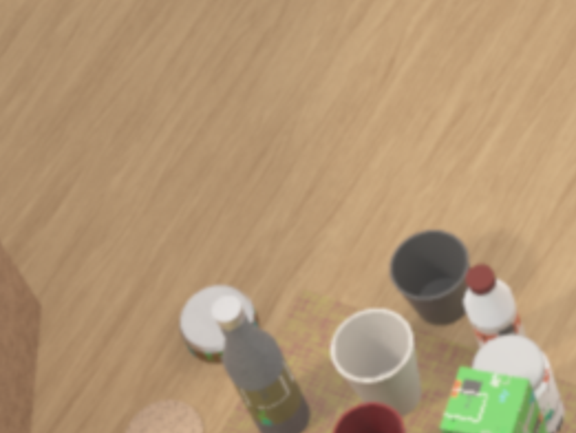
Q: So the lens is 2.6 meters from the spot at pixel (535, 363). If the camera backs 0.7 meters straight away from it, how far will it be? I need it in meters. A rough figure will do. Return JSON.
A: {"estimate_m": 3.3}
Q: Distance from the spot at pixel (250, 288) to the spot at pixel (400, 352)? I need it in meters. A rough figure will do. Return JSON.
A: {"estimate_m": 0.2}
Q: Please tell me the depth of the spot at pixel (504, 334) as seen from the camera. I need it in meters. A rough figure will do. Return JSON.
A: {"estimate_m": 2.7}
